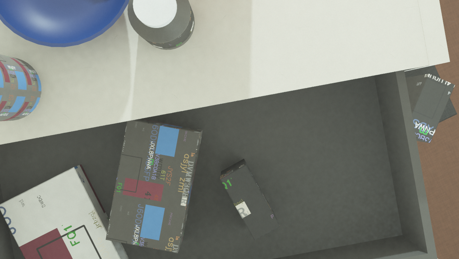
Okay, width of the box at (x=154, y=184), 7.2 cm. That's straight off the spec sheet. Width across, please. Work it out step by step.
Real size ≈ 7.2 cm (from the question)
So the width is 7.2 cm.
